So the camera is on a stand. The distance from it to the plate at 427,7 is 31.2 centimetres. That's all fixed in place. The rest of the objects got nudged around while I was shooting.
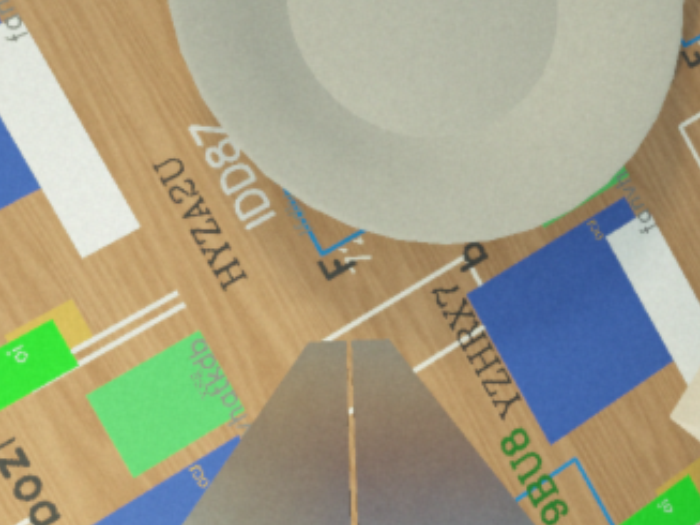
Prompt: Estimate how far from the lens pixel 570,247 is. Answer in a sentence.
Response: The depth is 33 centimetres.

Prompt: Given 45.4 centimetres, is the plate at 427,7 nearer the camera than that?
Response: Yes

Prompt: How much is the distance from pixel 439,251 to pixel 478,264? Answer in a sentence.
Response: I get 2.2 centimetres.

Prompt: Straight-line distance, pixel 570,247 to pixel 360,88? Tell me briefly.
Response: Straight line: 13.8 centimetres.

